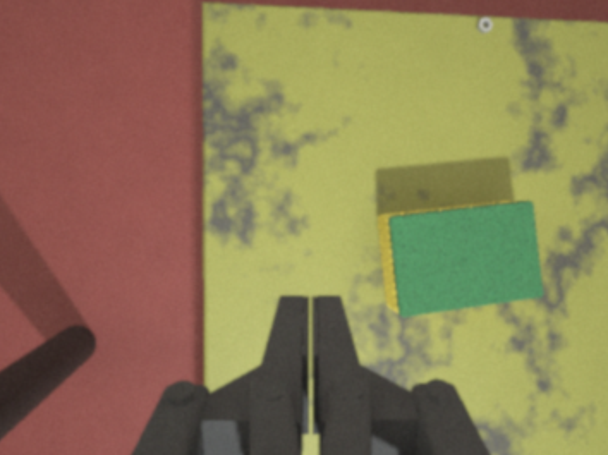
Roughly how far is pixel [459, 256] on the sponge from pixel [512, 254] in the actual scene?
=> 39 millimeters
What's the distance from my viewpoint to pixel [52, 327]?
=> 1047 millimeters
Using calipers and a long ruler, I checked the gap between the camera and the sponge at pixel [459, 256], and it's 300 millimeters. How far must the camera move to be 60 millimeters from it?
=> 240 millimeters
